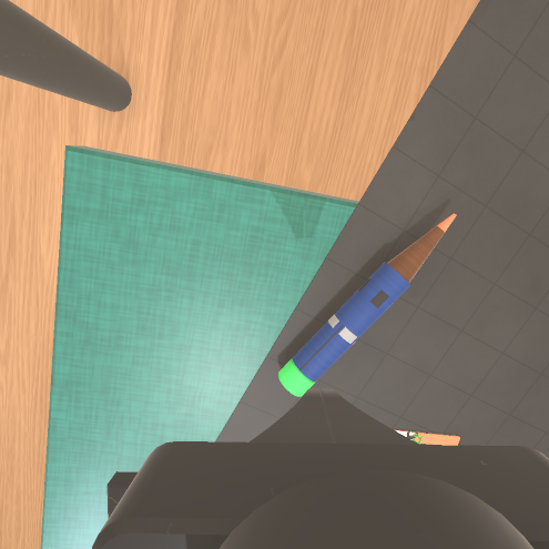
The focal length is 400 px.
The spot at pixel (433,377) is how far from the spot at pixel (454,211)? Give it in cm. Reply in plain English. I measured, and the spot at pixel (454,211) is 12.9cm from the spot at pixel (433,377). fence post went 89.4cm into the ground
12.9cm
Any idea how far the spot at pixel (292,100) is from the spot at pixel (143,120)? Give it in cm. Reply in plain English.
Straight line: 48.6cm.
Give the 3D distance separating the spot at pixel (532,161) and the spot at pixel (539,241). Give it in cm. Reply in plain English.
Straight line: 5.8cm.
